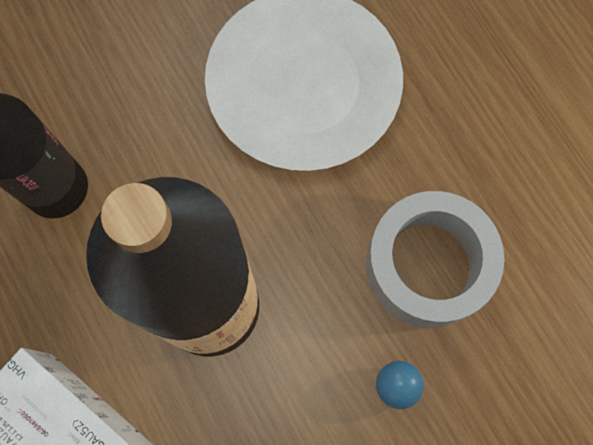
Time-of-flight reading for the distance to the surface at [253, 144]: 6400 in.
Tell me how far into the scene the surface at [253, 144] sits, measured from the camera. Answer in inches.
That 6400 in doesn't fit this picture. I'd estimate 25.8 in.
